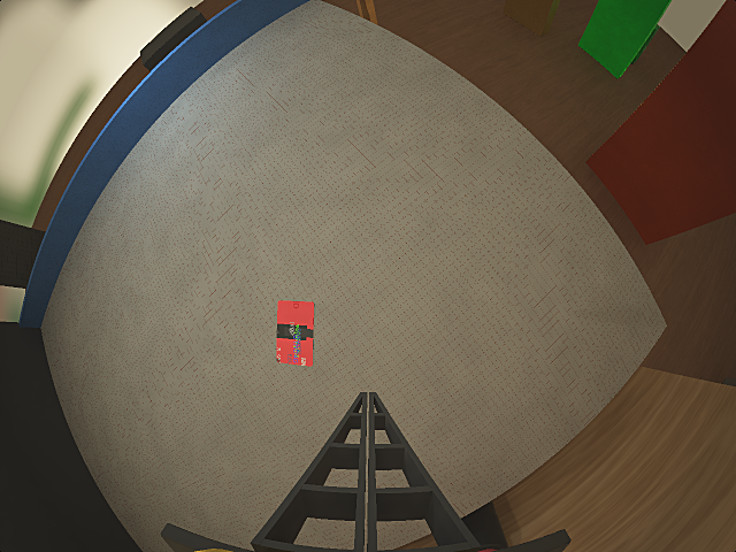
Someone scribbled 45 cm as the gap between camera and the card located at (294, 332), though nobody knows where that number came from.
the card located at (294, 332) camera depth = 36.9 cm
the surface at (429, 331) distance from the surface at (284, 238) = 23.2 cm
